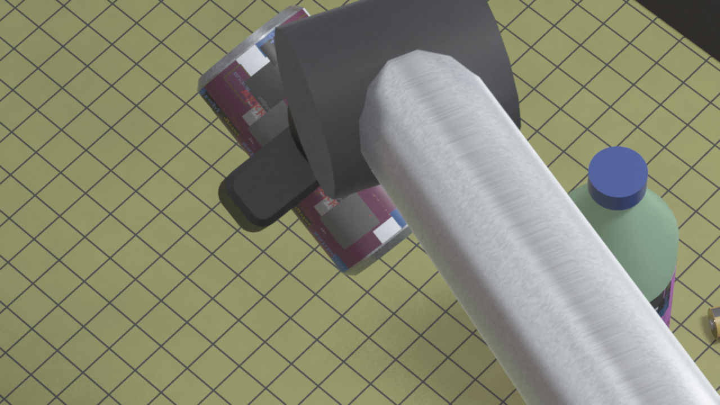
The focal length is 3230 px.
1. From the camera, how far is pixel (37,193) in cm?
Close to 186.8 cm.
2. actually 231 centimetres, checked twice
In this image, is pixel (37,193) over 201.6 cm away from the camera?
Yes
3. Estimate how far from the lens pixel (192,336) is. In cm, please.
224.7 cm from the camera.
